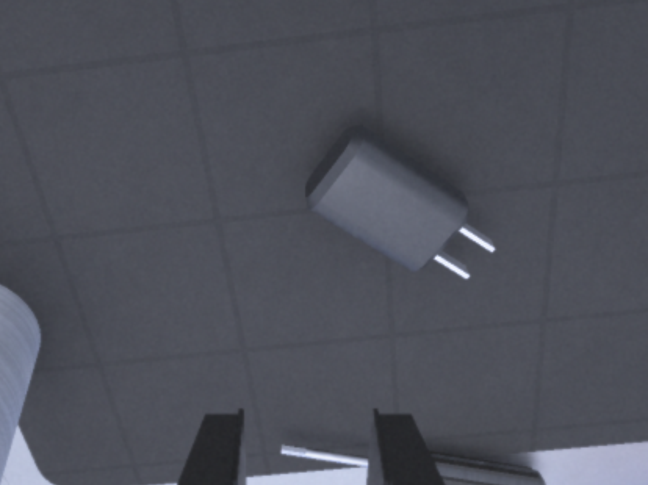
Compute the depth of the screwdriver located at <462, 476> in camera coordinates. about 11.5 in
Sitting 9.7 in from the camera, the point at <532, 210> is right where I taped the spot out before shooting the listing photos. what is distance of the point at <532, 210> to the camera 9.7 in
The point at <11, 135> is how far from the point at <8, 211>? about 1.1 in
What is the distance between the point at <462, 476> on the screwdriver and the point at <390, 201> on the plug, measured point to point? about 5.4 in
